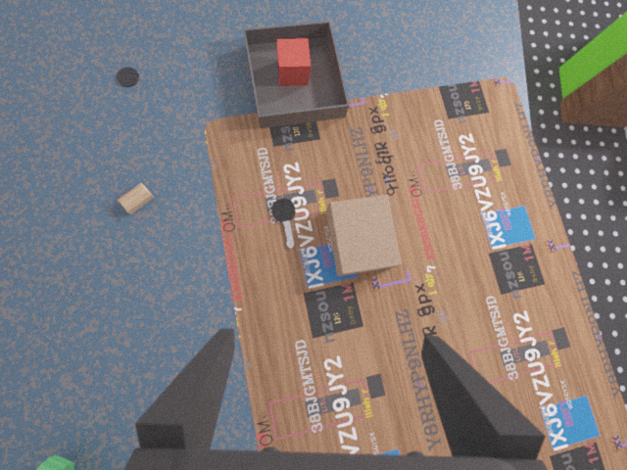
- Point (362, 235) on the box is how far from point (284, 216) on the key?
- 3.3 inches
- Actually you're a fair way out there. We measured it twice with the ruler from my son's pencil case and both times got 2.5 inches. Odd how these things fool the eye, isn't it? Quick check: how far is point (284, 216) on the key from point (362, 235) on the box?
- 2.5 inches
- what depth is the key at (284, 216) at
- 10.4 inches
